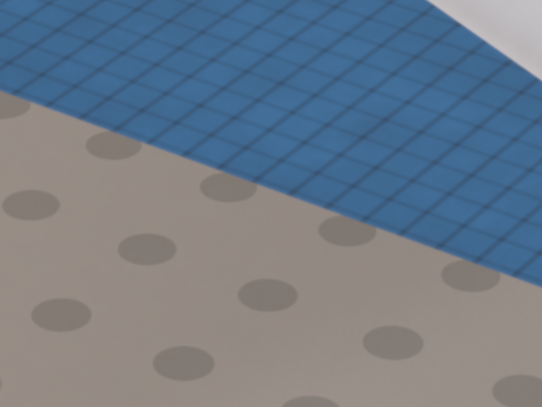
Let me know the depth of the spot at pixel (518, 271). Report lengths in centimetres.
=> Approximately 231.4cm
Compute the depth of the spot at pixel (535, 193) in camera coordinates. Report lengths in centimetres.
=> Approximately 239.2cm
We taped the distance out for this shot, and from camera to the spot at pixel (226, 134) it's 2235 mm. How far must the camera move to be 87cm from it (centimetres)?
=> 136.5cm
